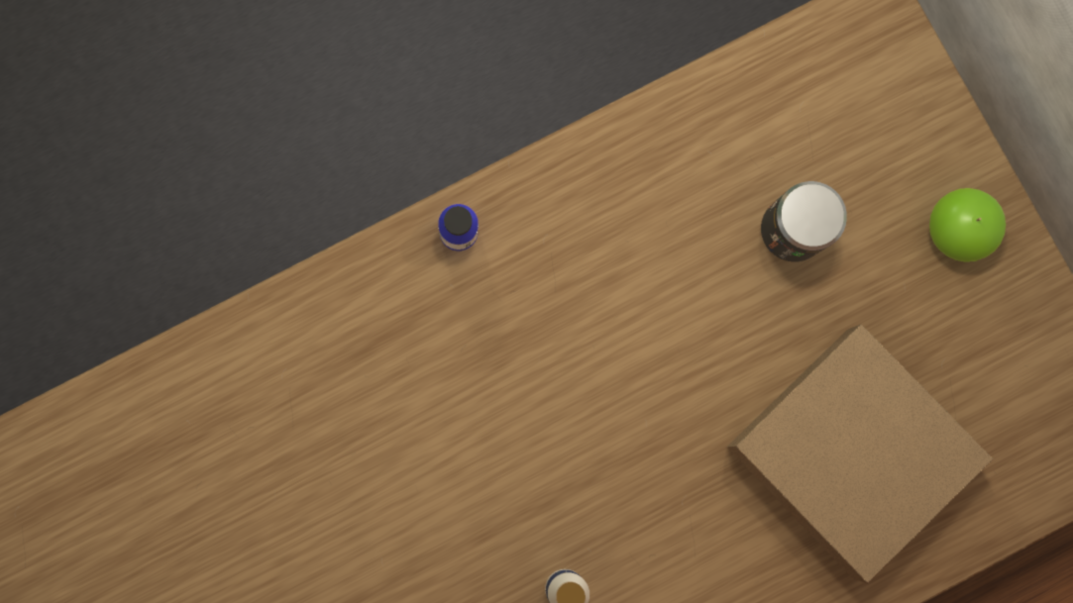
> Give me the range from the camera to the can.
About 1.79 metres
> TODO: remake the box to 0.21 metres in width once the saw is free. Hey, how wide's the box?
About 0.2 metres
